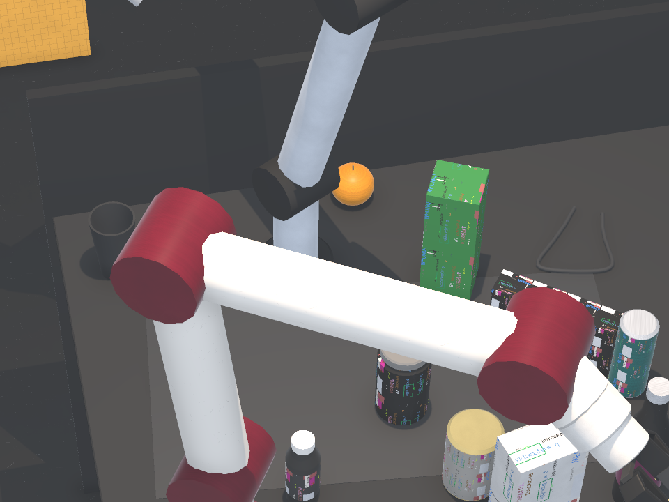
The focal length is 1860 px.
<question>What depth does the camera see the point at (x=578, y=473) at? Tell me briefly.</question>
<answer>It's roughly 2.33 m from the lens.</answer>
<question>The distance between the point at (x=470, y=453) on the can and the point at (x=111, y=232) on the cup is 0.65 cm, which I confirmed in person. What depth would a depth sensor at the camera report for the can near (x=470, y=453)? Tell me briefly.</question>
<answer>Somewhere near 2.36 m.</answer>
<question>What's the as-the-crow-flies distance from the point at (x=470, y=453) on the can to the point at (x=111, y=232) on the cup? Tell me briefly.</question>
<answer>I think there's been a mix-up: it looks like 0.65 m, not 0.65 cm.</answer>
